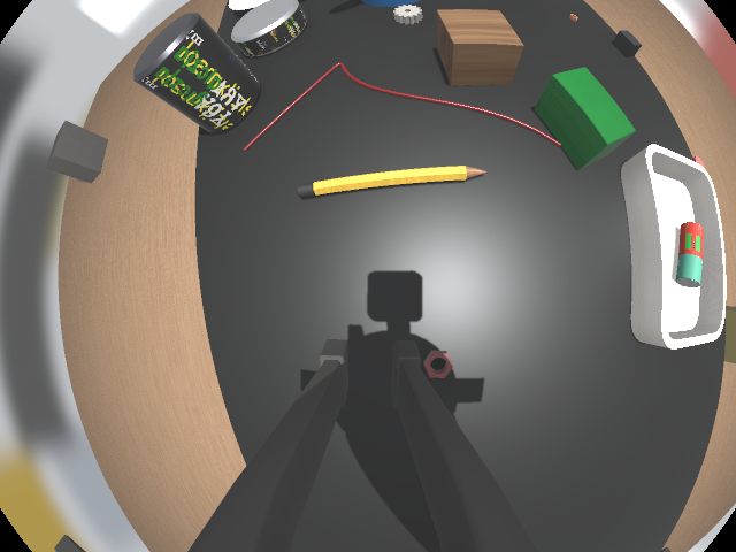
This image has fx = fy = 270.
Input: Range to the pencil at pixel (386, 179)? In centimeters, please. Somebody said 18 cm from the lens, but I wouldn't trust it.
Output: 16.9
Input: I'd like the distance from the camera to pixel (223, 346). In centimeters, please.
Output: 19.9
